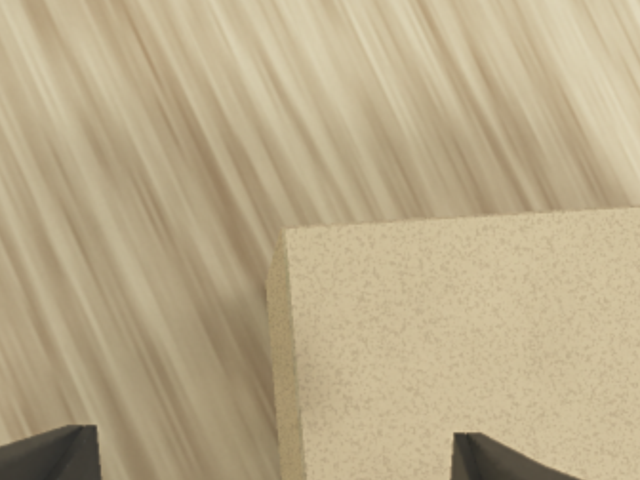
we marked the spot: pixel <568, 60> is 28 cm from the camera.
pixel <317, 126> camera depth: 26.3 cm
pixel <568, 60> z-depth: 28 cm
